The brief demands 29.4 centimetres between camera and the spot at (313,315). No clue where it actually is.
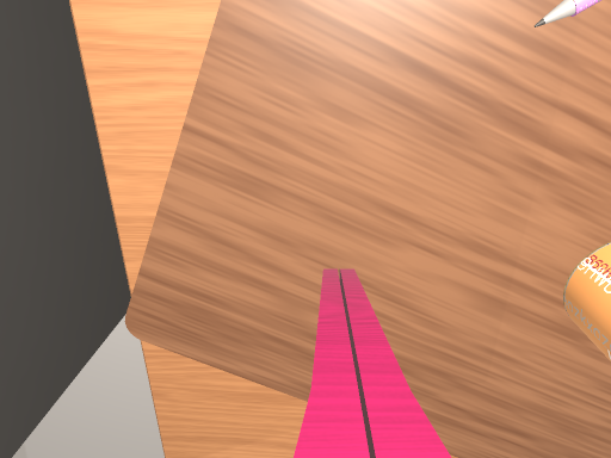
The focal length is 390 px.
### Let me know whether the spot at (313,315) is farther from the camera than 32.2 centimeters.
no

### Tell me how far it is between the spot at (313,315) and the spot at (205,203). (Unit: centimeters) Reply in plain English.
About 9.7 centimeters, straight-line.

